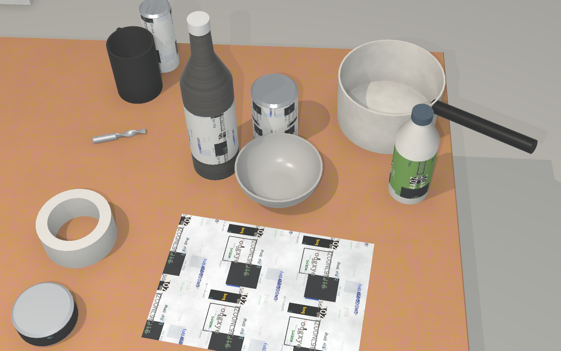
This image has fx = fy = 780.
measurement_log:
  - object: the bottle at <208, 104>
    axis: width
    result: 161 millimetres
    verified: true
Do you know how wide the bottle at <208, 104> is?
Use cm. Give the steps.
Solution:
Actual size ≈ 16.1 cm (from the question)
Answer: 16.1 cm
